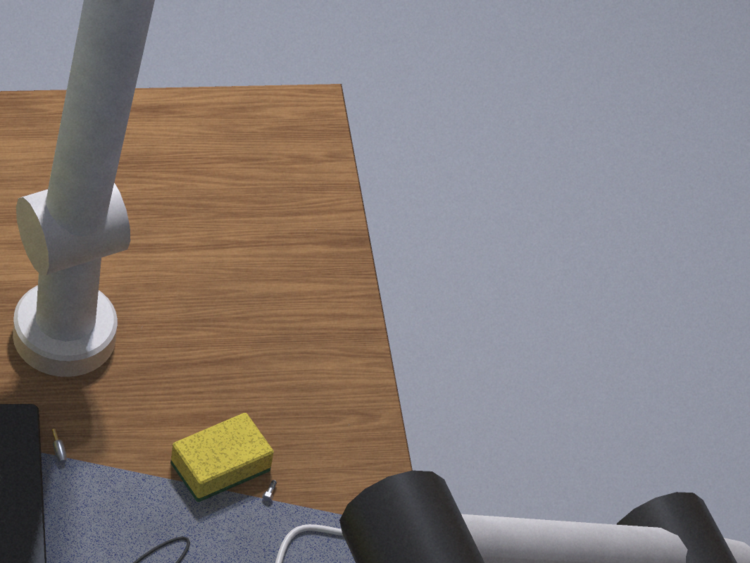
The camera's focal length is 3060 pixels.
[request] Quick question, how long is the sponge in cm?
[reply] Approx. 10 centimeters.
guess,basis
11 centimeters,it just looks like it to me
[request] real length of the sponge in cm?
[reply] Approx. 10 centimeters.
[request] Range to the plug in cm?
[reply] Approx. 313 centimeters.
